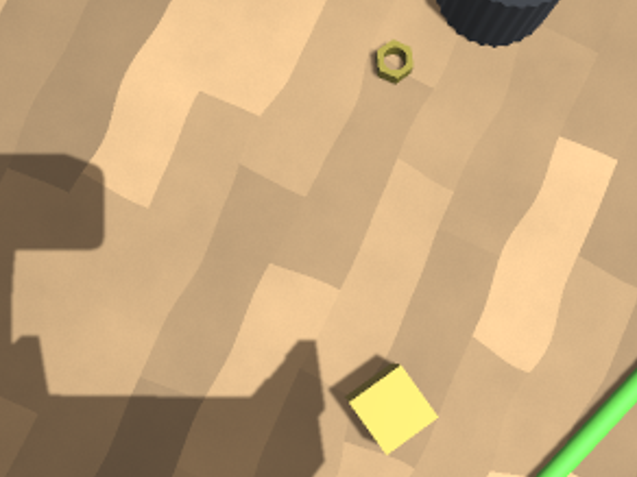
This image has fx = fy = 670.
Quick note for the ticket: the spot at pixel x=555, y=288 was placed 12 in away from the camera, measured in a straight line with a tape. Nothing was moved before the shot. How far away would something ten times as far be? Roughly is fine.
120 in
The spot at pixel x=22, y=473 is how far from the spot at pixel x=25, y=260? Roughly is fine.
about 4 in
